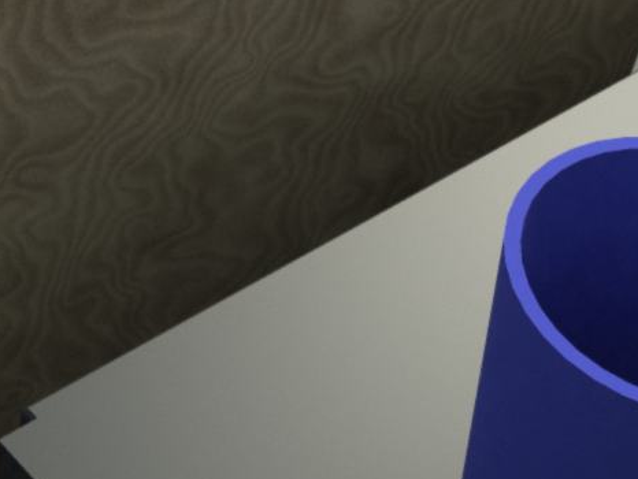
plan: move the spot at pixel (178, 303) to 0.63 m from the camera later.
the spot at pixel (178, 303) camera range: 0.65 m
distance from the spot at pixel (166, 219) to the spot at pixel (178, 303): 0.04 m
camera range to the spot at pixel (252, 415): 0.46 m
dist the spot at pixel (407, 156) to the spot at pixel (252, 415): 0.21 m
